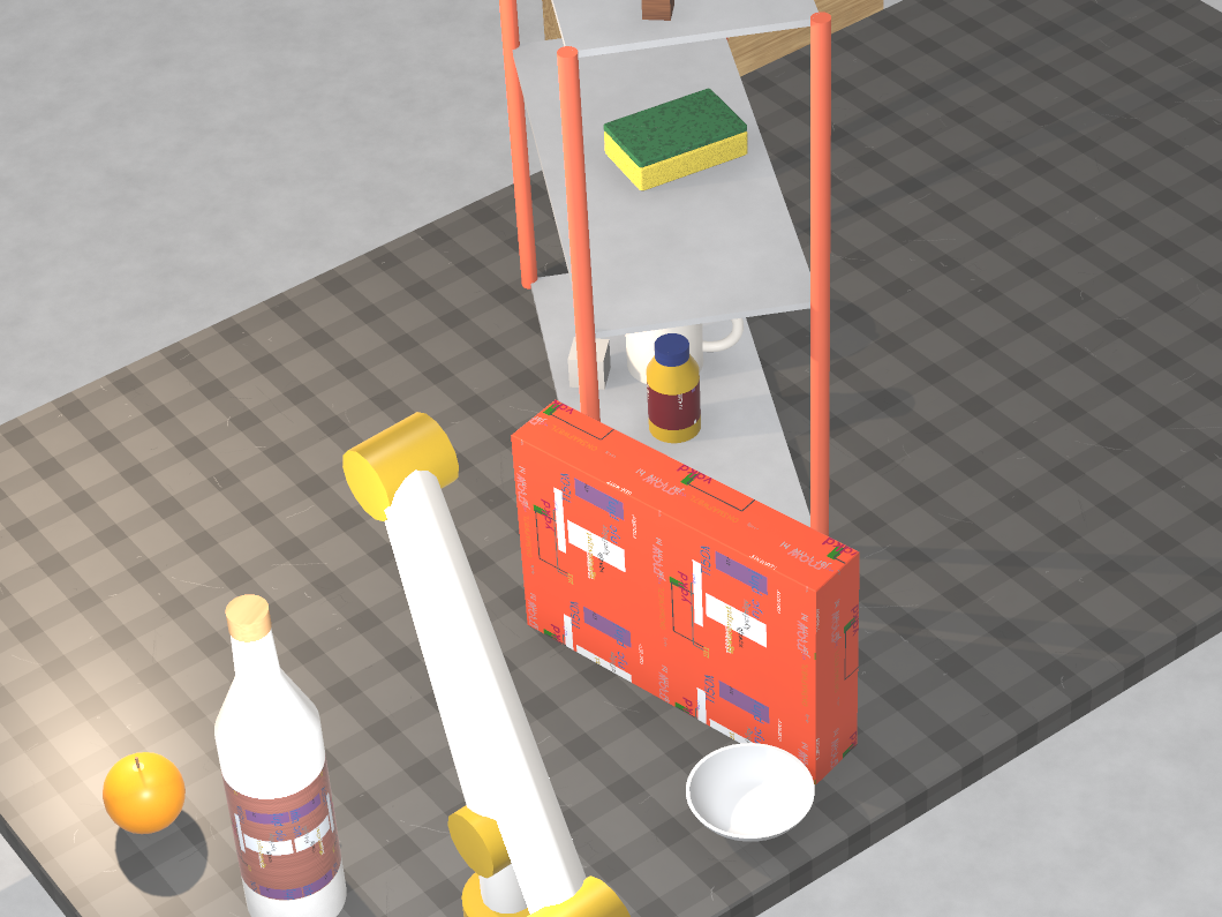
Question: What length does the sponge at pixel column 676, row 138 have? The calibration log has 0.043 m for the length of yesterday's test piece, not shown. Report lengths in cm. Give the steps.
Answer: Depth ≈ 246.6 cm
Edges: (612, 161), (738, 117)
Size in the image = √((738 − 612)² + (161 − 117)²) = 133 px
Focal length ≈ 2990 px
Actual size = depth × size in the image / focal length = 246.6 × 133 / 2990 = 11.0 cm
